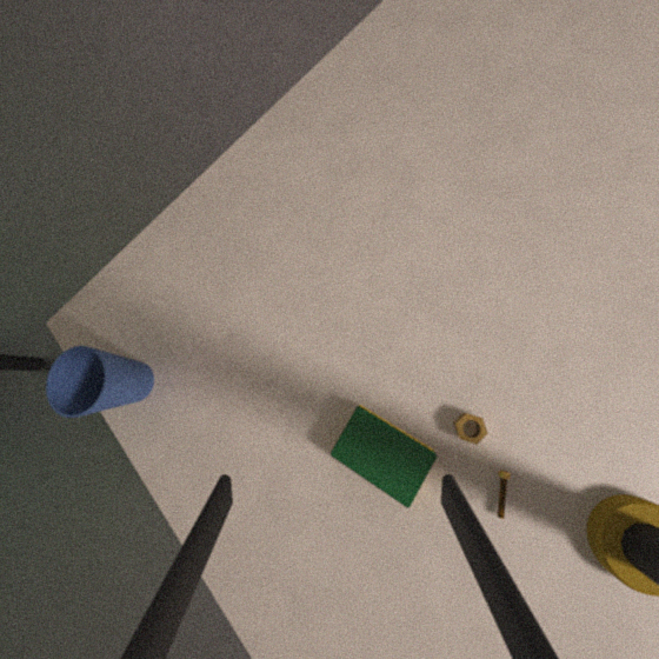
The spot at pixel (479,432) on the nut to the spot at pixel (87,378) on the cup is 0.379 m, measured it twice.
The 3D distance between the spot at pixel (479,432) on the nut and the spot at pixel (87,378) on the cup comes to 0.379 m.
